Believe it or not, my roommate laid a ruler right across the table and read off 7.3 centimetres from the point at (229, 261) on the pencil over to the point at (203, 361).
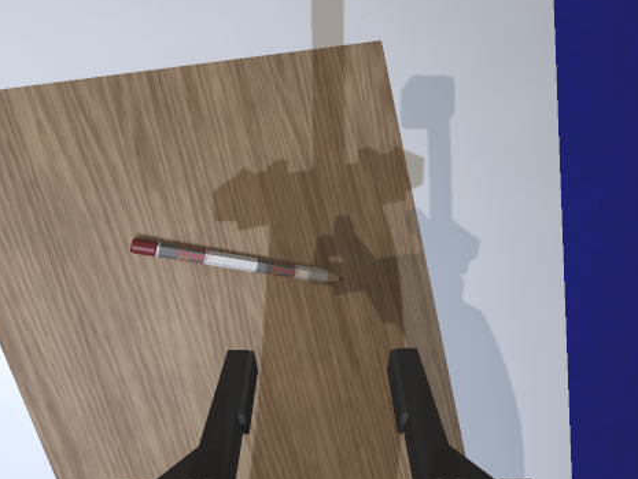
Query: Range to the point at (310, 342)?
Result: In camera coordinates, the point at (310, 342) has a depth of 27.9 centimetres.
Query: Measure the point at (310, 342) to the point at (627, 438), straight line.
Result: As the crow flies, the point at (310, 342) to the point at (627, 438) is 195.2 centimetres.
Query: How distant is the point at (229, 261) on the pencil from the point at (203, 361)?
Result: The direct distance between the point at (229, 261) on the pencil and the point at (203, 361) works out to 7.3 centimetres.
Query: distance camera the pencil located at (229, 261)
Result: Relative to the camera, the pencil located at (229, 261) sits at a depth of 24.5 centimetres.
